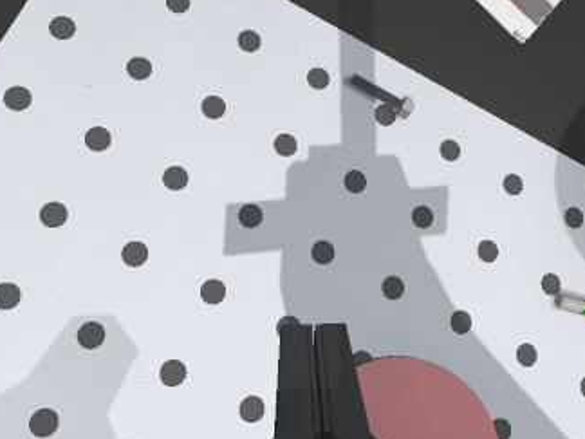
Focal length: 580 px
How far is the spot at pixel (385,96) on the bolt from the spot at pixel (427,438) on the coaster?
16.5 centimetres
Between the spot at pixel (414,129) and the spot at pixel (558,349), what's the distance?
13.5 centimetres
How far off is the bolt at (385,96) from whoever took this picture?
28.7 centimetres
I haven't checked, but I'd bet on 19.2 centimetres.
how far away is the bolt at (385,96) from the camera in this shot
28.7 centimetres
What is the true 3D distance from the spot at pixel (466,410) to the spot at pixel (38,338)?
19.9 centimetres
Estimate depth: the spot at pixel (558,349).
29.9 centimetres
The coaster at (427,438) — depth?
27.5 centimetres
